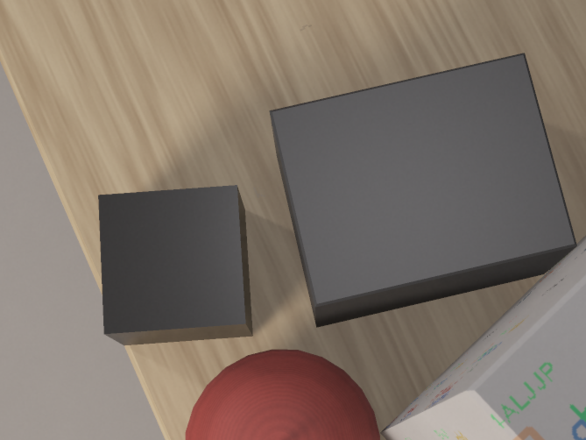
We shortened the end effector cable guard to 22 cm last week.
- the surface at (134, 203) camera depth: 45.4 cm.
